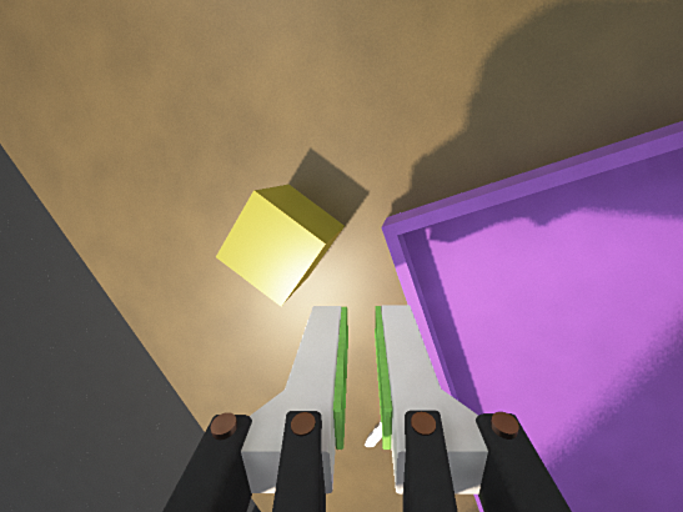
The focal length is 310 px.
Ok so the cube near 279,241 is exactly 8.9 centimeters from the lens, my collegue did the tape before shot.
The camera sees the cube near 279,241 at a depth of 8.9 centimeters.
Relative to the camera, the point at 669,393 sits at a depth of 9.7 centimeters.
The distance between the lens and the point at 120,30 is 10.7 centimeters.
